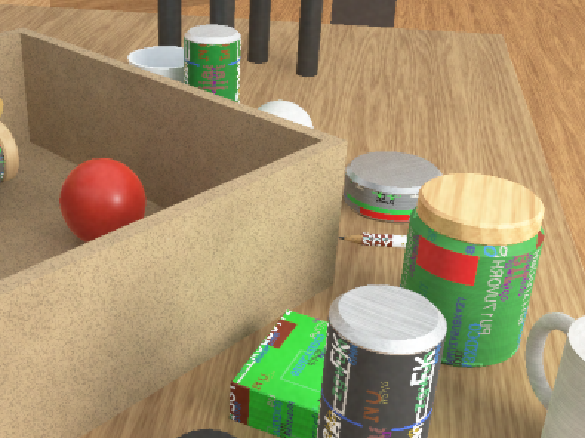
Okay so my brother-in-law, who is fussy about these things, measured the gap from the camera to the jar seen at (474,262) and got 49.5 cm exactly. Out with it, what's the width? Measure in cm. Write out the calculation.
Depth = 49.5 cm, as given
Edges: (405, 255), (532, 285)
Size in pixels = √((532 - 405)² + (285 - 255)²) = 130 px
Focal length ≈ 860 px
Physical size = depth · size in pixels / focal length = 49.5 · 130 / 860 = 7.5 cm
